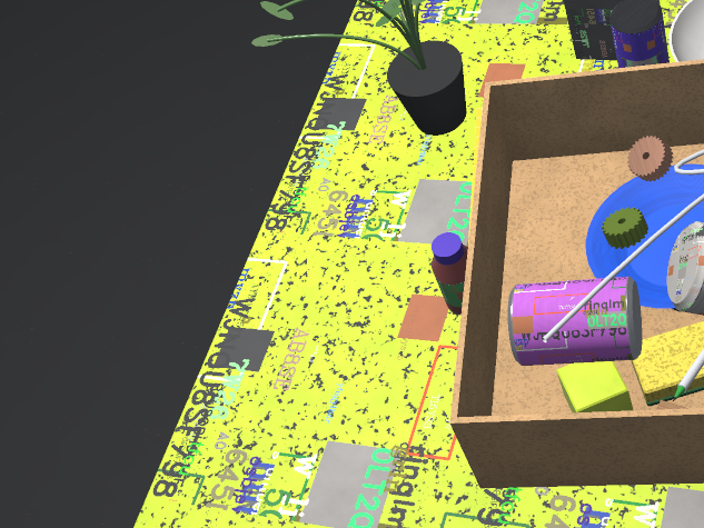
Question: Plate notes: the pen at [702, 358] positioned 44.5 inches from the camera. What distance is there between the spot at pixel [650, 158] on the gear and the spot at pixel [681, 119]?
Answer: approx. 2.8 inches

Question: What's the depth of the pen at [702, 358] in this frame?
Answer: 44.5 inches

